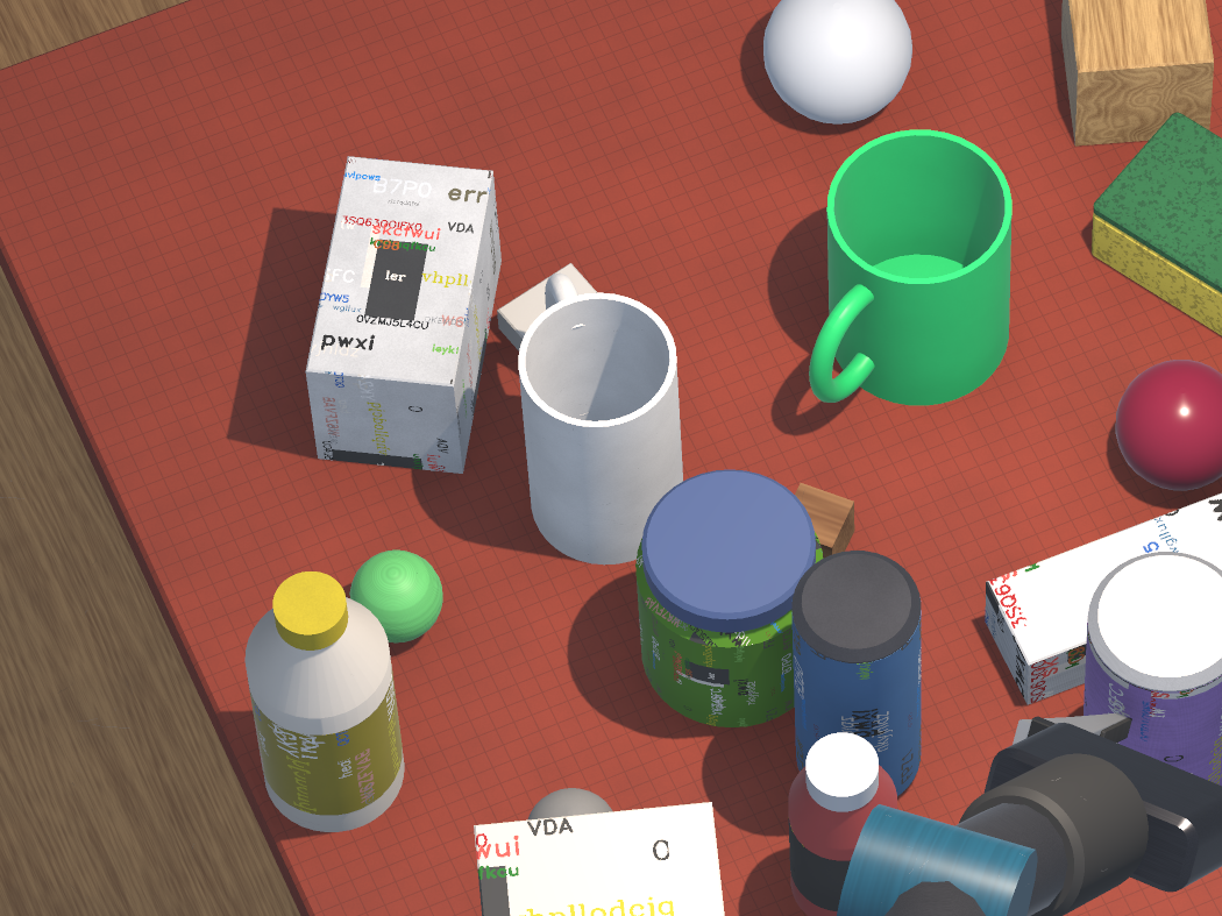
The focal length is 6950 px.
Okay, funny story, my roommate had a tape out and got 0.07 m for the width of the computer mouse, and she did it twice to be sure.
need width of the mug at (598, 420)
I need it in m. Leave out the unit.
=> 0.07
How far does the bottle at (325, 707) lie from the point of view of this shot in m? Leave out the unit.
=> 2.86
